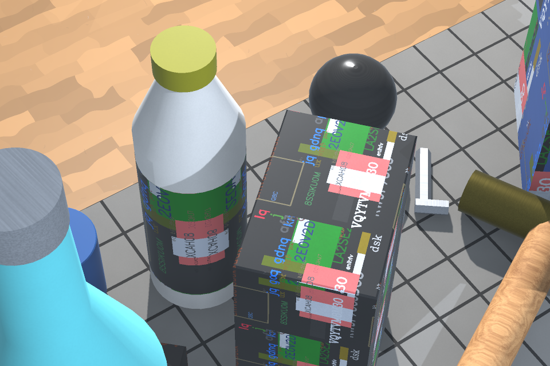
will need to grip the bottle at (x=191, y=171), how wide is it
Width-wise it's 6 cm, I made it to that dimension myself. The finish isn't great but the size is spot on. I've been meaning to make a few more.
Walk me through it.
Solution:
Actual size = 6.0 cm (as stated)
There's nothing to calculate: the width is 6.0 cm.
